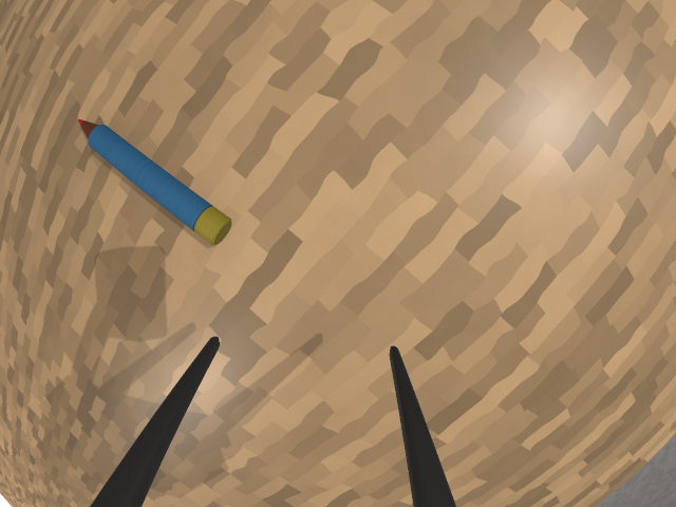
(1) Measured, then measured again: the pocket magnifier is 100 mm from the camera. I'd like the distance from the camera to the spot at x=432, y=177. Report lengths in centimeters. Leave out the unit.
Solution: 14.7
